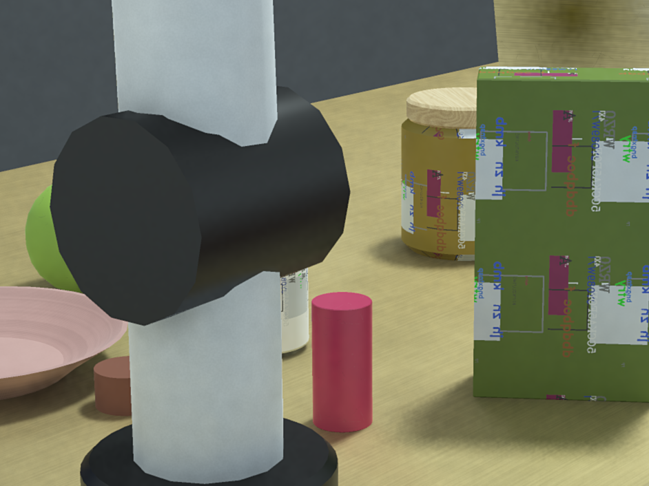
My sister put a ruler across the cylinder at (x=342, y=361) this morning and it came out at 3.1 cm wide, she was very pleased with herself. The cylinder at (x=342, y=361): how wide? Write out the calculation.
Real size = 3.1 cm (given)
There's nothing to calculate: the width is 3.1 cm.
